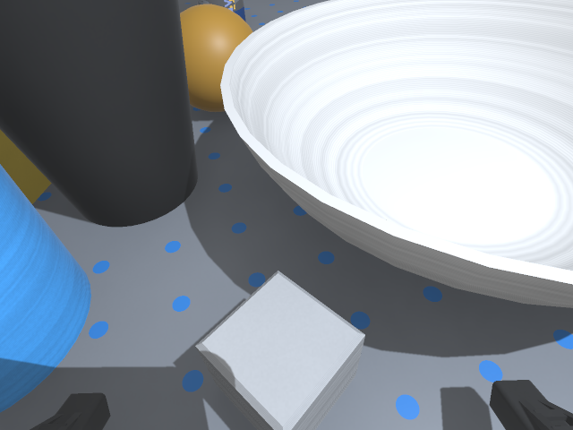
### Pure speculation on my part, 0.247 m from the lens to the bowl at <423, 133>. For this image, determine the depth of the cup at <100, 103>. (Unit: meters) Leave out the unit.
0.107

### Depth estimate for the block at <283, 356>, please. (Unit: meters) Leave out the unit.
0.079

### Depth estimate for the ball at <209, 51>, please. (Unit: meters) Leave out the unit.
0.176

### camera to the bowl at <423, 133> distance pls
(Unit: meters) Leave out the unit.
0.183

